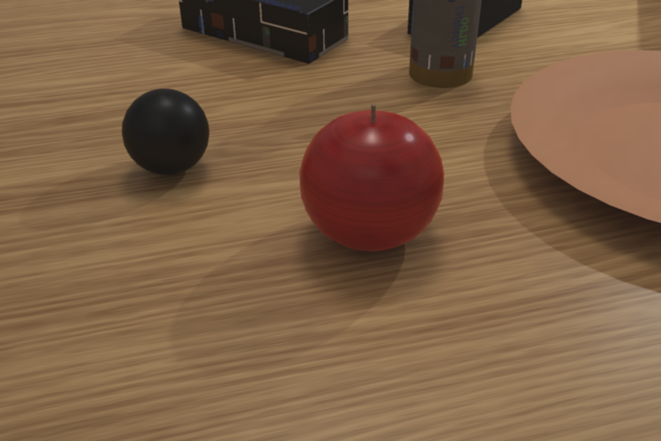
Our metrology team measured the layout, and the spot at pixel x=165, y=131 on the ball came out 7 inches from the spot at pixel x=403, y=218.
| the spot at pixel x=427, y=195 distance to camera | 17 inches |
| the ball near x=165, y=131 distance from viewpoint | 19 inches |
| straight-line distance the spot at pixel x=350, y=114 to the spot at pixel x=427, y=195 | 3 inches |
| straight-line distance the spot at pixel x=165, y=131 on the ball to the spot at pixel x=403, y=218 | 7 inches |
